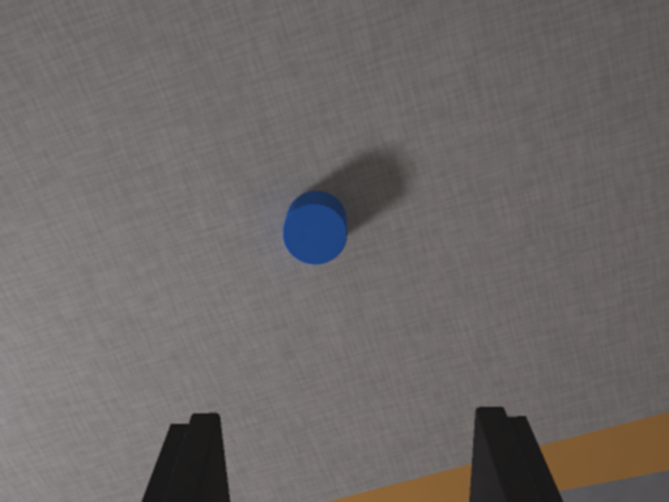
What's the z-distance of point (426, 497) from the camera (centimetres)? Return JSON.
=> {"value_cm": 48.4}
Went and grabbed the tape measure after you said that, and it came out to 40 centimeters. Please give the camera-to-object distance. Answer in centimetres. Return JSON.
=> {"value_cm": 40}
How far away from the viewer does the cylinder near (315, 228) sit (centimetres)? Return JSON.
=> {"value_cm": 31.4}
